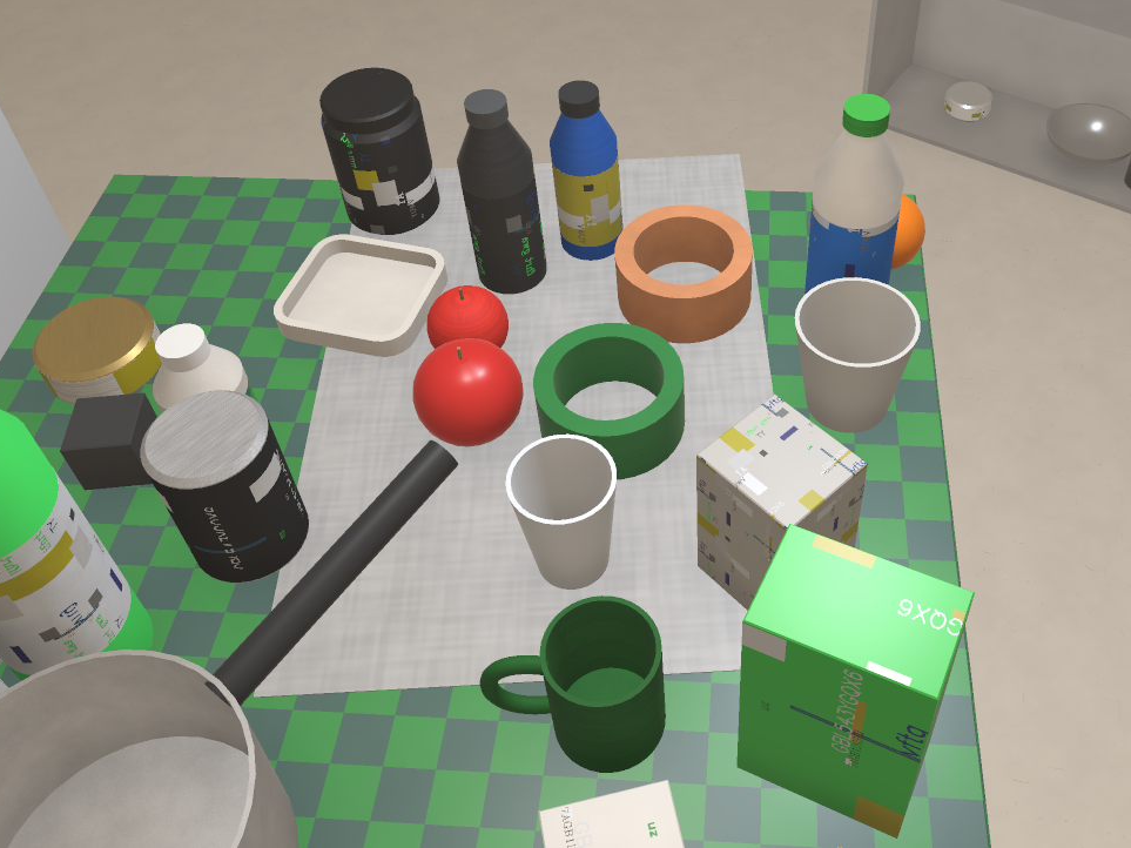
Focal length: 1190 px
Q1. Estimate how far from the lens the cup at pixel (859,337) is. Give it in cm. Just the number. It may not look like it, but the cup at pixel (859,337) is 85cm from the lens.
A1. 85

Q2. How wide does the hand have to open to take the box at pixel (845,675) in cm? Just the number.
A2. 9.4

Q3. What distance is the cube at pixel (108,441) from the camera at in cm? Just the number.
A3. 78.6

